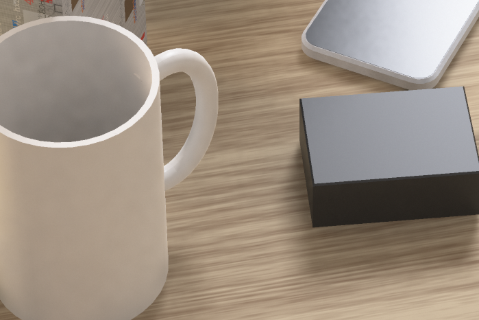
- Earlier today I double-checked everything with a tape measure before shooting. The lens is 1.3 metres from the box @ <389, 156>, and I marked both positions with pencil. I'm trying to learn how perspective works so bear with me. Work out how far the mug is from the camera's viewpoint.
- About 1.2 metres
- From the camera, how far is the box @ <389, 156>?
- 1.3 metres
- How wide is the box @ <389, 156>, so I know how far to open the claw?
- About 0.079 metres
